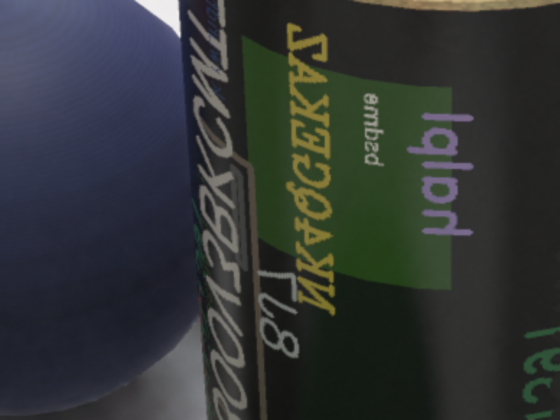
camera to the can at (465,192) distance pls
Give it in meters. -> 0.279 m.
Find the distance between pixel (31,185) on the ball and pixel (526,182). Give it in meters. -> 0.096 m.
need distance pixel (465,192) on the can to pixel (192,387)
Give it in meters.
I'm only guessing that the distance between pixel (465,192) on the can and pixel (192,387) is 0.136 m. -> 0.129 m.
